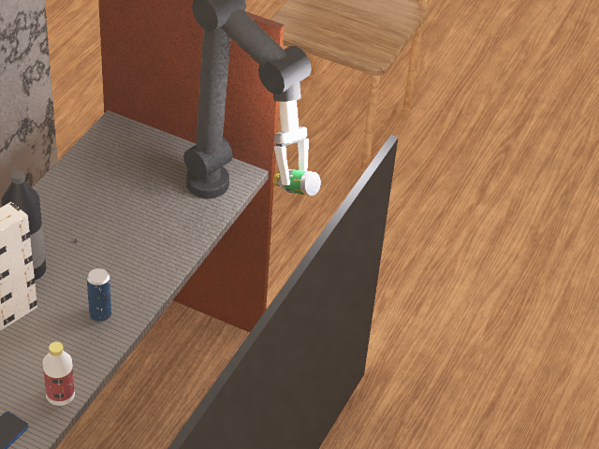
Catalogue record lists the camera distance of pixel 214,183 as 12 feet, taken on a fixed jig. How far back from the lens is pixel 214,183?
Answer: 12 feet.
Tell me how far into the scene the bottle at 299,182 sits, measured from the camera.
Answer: 11.1 feet.
